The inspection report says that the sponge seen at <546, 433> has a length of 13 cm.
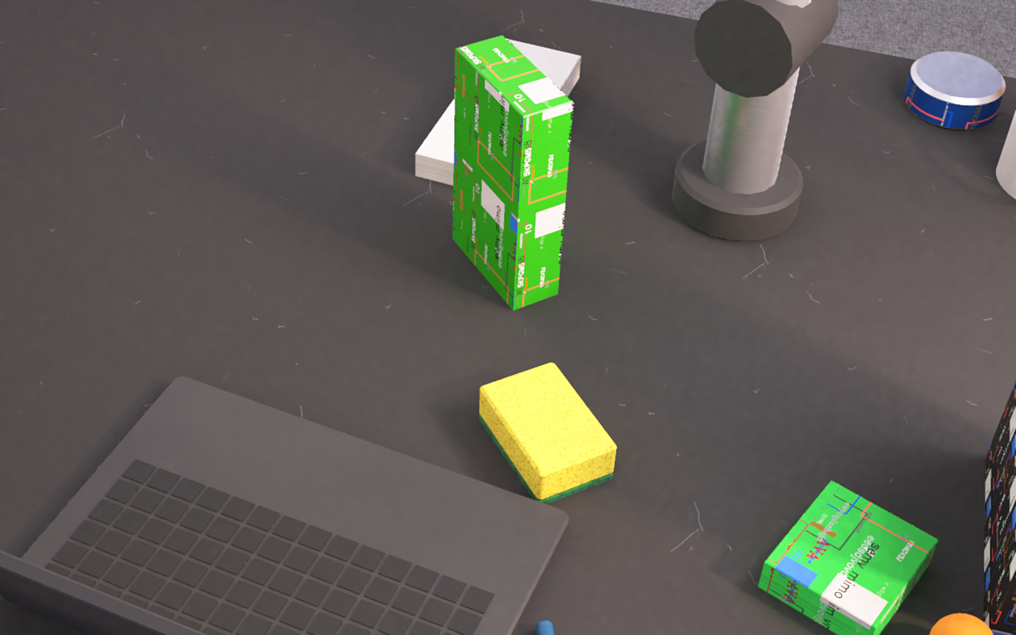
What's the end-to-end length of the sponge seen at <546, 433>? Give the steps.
Actual size = 13.0 cm (given)
No estimate is needed, so the answer is 13.0 cm.
